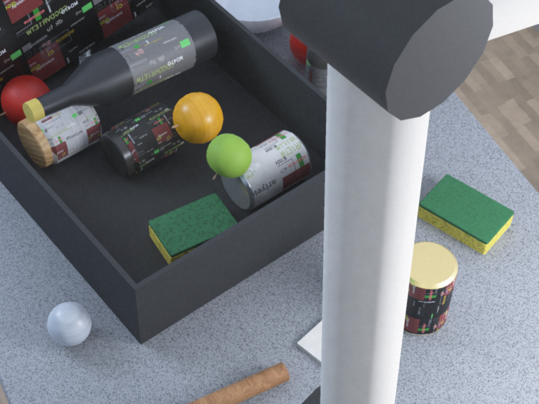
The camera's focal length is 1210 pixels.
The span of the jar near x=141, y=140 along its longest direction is 0.11 m.
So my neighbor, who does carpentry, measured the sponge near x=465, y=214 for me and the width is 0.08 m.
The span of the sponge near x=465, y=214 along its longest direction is 0.12 m.
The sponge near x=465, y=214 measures 0.08 m across.
